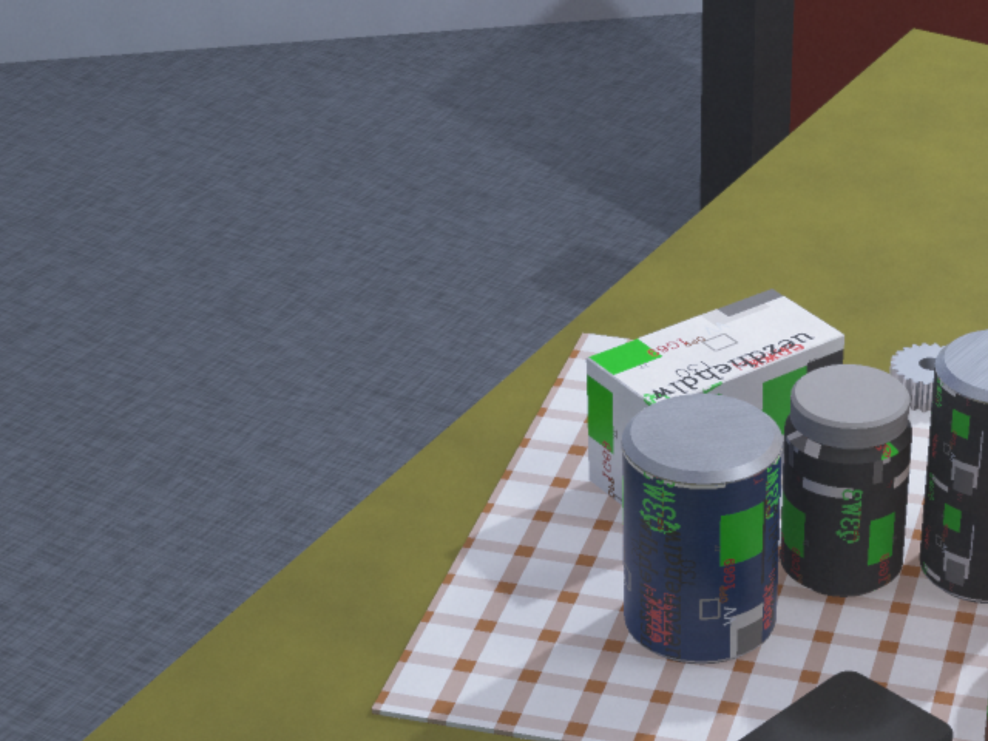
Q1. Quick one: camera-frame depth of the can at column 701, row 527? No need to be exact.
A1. roughly 1.07m

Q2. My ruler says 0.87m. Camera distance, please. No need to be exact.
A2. 0.87m

